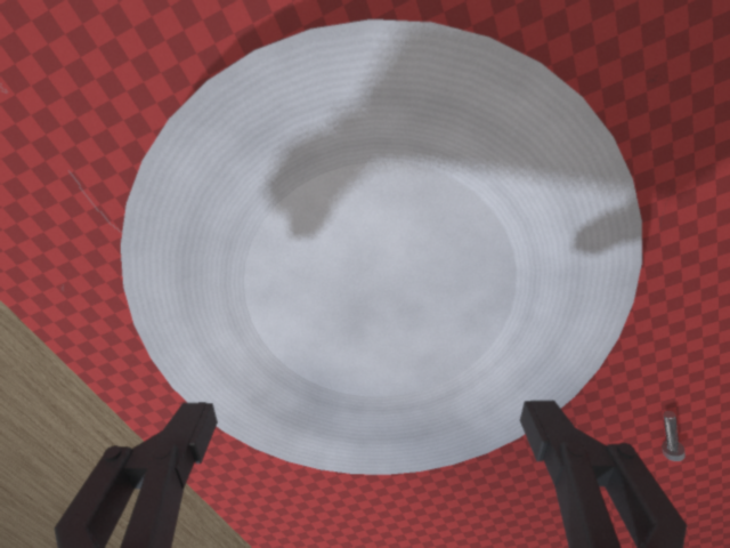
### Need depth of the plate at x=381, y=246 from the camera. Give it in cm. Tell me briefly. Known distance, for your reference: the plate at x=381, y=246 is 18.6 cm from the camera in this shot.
The camera is 18.6 cm from the plate at x=381, y=246.

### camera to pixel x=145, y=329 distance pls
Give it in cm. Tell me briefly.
That's 19.1 cm.

